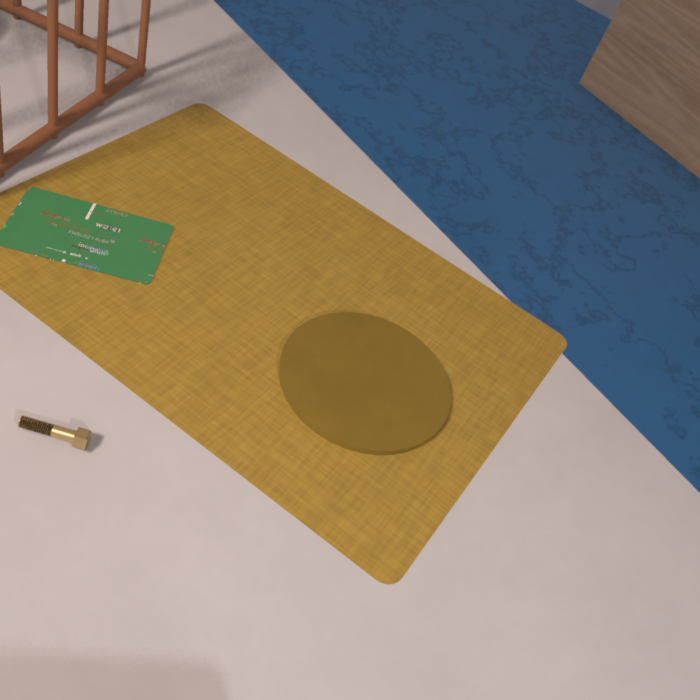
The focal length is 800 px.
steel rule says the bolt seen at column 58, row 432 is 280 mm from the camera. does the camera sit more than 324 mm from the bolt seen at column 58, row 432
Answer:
no
